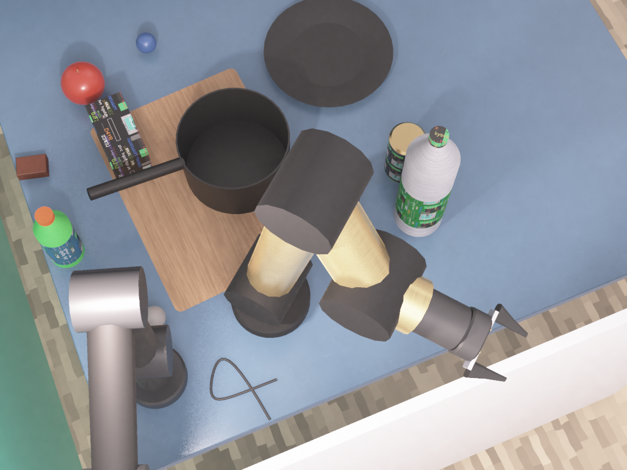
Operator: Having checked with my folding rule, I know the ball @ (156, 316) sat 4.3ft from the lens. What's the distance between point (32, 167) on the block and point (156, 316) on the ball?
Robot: 1ft.
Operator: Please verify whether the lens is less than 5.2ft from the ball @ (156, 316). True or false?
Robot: True.
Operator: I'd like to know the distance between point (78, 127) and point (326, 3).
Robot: 1.4ft.
